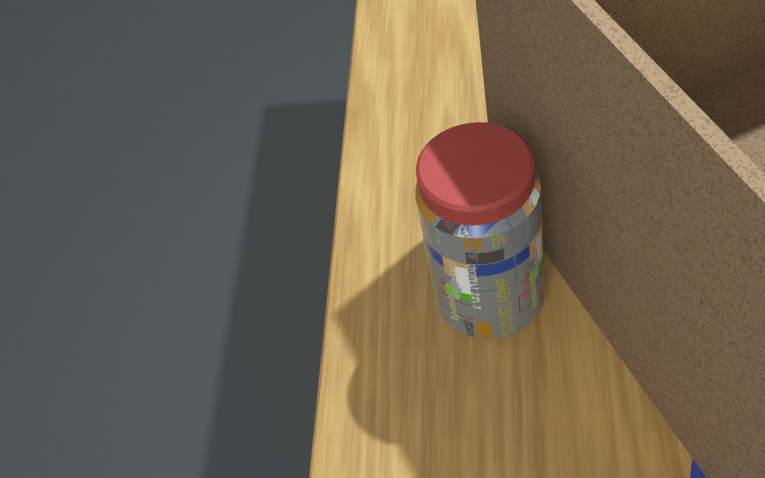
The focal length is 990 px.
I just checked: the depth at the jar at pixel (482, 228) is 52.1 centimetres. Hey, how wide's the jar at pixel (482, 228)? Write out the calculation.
Distance from the camera = 52.1 cm (as stated)
Edge pixels: (423, 233), (542, 228)
Apparent span = √((542 - 423)² + (233 - 228)²) = 119 px
True span = distance from the camera × apparent span / focal length = 52.1 × 119 / 990 = 6.3 cm
